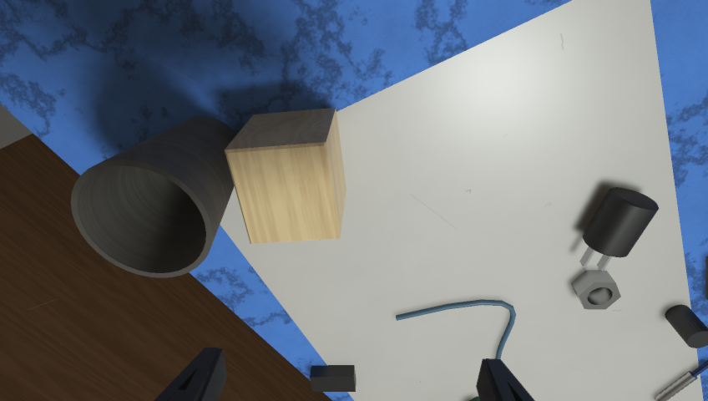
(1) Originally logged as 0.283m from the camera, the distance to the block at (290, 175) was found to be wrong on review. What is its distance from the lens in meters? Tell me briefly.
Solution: That's 0.207m.
